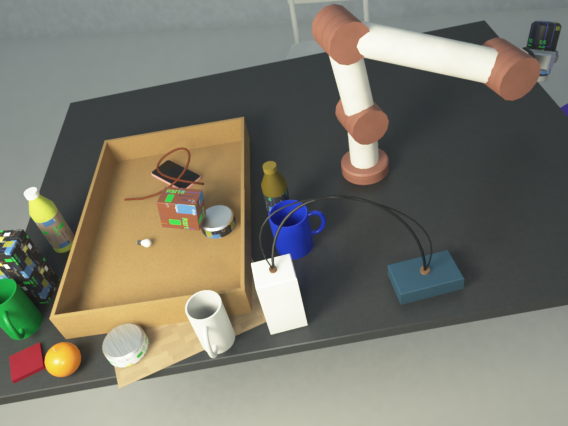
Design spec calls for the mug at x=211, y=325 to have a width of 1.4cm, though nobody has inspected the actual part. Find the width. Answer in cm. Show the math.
Distance from the camera ≈ 98.8 cm
Opposite edges: (194, 330), (227, 314)
Apparent size = √((227 - 194)² + (330 - 314)²) = 37 px
Focal length ≈ 530 px
Real size = distance from the camera · apparent size / focal length = 98.8 · 37 / 530 = 6.9 cm
